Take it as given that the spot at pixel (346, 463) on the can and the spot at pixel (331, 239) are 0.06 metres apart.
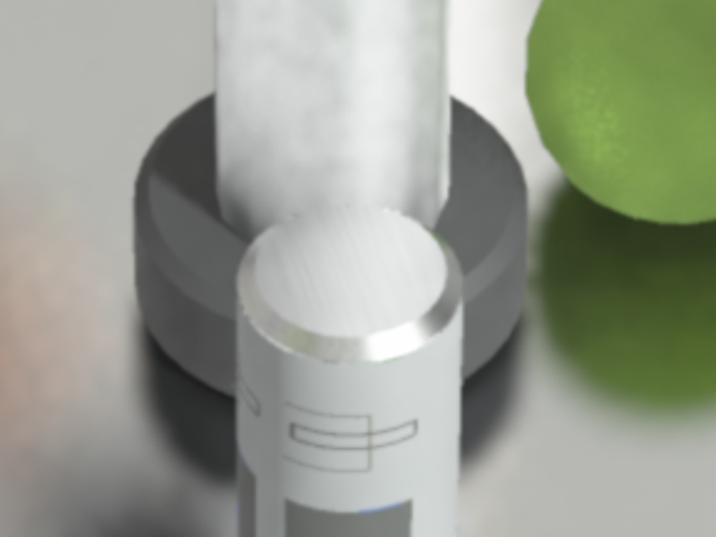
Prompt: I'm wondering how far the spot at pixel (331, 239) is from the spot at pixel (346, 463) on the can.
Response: 0.06 metres

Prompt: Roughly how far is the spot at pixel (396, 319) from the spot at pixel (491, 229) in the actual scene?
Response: 0.19 metres

